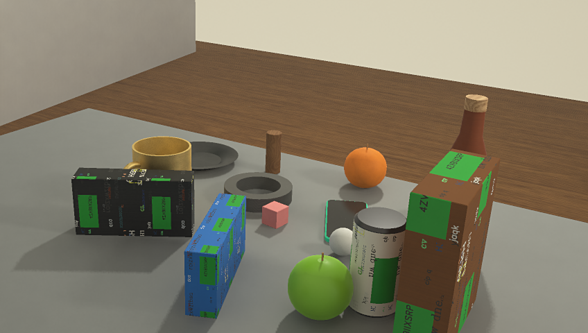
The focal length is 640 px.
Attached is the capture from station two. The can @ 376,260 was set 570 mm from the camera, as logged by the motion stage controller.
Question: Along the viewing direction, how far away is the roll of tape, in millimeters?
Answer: 855 mm

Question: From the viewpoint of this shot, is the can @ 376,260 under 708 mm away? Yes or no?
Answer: yes

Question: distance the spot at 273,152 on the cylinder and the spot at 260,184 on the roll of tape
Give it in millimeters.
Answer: 62 mm

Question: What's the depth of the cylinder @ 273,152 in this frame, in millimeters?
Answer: 896 mm

